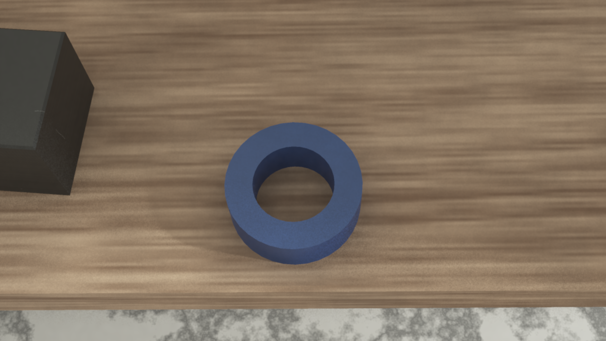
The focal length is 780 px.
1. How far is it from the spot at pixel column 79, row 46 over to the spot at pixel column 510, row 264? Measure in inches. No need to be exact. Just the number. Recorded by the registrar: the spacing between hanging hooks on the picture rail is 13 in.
8
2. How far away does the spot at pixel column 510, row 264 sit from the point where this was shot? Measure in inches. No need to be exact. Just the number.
12
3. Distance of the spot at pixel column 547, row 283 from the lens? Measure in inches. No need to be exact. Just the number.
12
